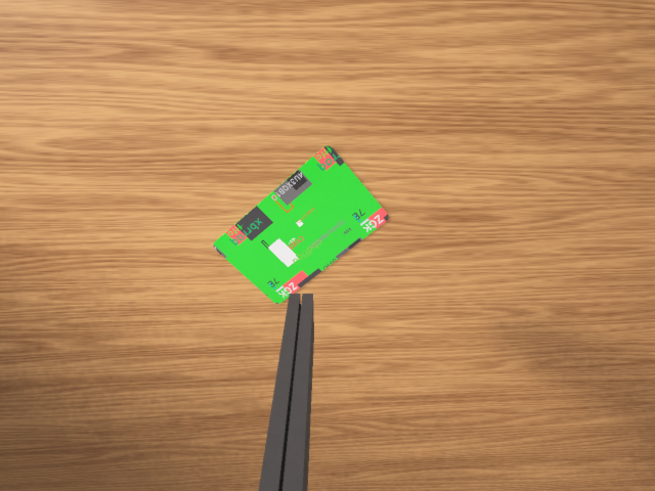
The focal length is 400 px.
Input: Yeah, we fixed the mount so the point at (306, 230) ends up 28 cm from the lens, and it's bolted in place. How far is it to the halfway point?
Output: 14 cm
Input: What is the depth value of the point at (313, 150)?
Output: ~25.8 cm
